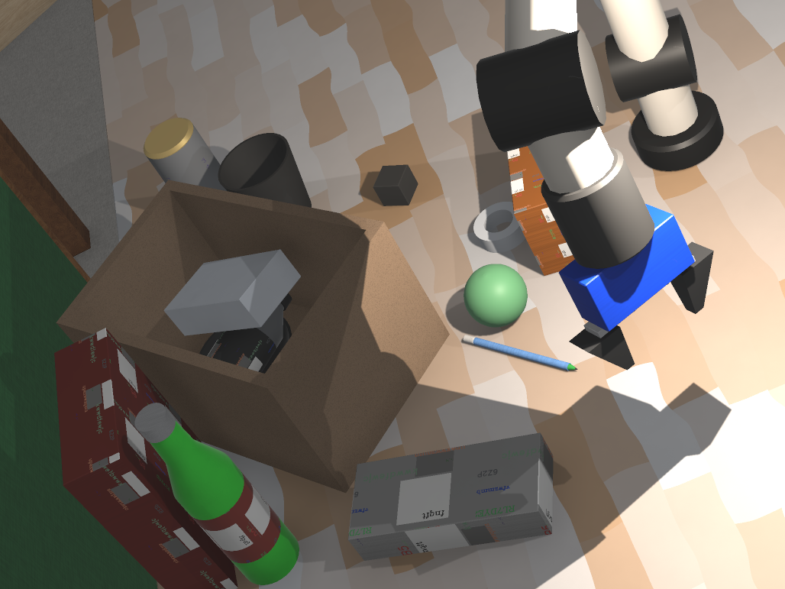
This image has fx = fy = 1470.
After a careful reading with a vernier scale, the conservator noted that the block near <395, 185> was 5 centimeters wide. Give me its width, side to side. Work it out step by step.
True size = 5.0 cm (given)
Answer: 5.0 cm
